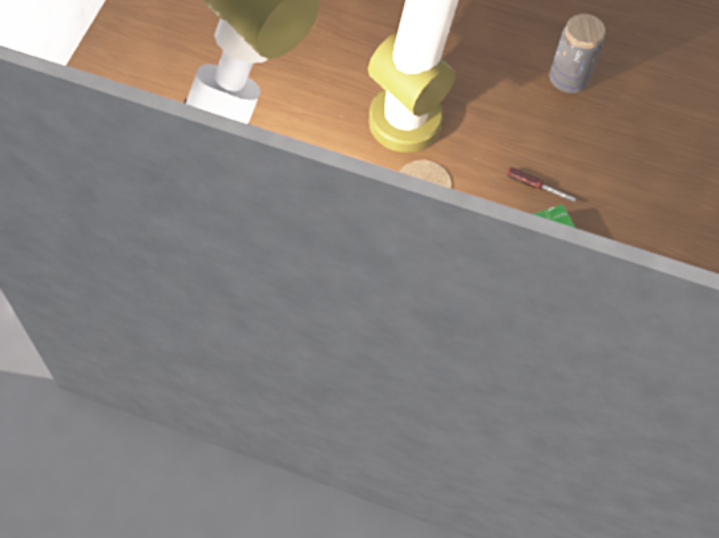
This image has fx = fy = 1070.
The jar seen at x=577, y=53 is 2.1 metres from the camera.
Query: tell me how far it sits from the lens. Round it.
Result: 2.1 metres
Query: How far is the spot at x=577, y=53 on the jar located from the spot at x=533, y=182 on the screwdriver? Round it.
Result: roughly 0.3 metres
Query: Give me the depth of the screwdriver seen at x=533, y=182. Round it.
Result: roughly 2.1 metres
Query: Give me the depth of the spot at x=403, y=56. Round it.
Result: roughly 1.9 metres
